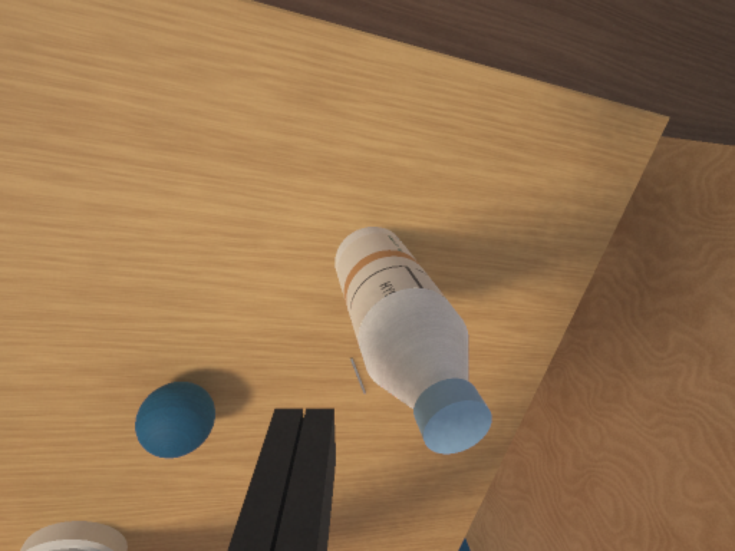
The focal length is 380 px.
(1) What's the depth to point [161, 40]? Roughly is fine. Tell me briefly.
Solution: Along the camera's viewing axis, point [161, 40] is 9 inches out.
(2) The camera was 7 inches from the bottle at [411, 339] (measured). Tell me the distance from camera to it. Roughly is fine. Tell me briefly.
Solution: The bottle at [411, 339] sits 7 inches from the camera.
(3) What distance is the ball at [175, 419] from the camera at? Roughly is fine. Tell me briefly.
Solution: The depth of the ball at [175, 419] is 11 inches.
